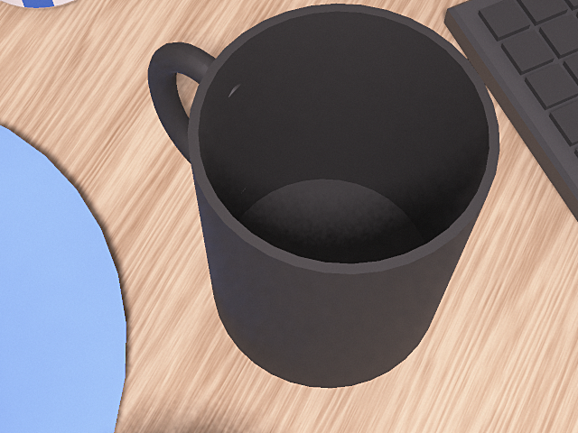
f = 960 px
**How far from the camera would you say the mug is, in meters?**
About 0.392 metres from the camera.

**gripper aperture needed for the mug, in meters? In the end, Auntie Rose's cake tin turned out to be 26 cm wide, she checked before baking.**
0.093 metres

